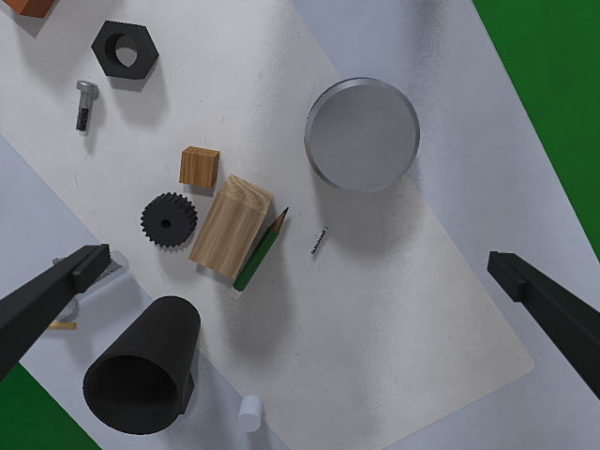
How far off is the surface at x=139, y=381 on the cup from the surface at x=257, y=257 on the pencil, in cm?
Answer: I'd say 14.4 centimetres.
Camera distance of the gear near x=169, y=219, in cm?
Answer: 38.3 centimetres or so.
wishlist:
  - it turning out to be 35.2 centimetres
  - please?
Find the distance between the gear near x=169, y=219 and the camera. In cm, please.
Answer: Roughly 38.3 centimetres from the viewpoint.
